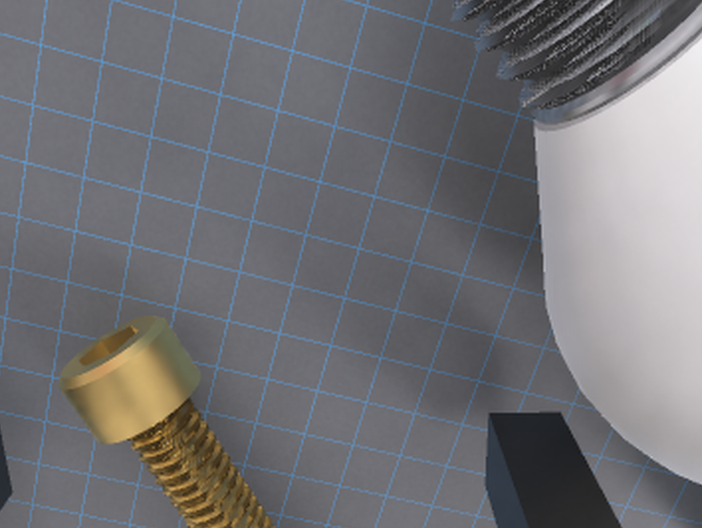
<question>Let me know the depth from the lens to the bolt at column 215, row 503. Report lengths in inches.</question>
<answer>4.9 in</answer>
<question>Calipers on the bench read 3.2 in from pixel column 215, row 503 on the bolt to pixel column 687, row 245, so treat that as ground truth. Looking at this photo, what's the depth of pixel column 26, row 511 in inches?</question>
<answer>5.5 in</answer>
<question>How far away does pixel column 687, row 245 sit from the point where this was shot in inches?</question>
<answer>3.1 in</answer>
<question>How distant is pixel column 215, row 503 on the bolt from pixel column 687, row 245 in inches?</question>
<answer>3.2 in</answer>
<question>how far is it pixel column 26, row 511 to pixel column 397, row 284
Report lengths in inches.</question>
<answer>3.1 in</answer>
